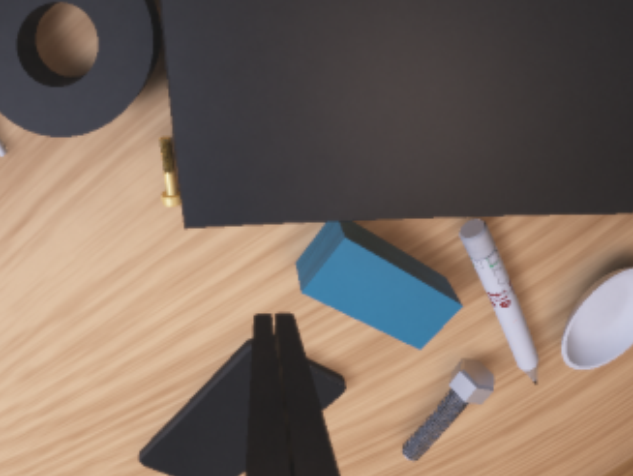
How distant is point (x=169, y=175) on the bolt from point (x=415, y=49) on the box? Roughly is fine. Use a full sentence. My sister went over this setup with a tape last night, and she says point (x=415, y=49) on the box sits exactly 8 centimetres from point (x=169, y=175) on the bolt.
Measured point to point, point (x=415, y=49) on the box and point (x=169, y=175) on the bolt are 8 centimetres apart.

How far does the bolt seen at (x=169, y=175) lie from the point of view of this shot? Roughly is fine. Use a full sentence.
The distance from the camera to the bolt seen at (x=169, y=175) is 14 centimetres.

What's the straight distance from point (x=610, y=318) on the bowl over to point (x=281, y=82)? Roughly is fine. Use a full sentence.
The distance from point (x=610, y=318) on the bowl to point (x=281, y=82) is 20 centimetres.

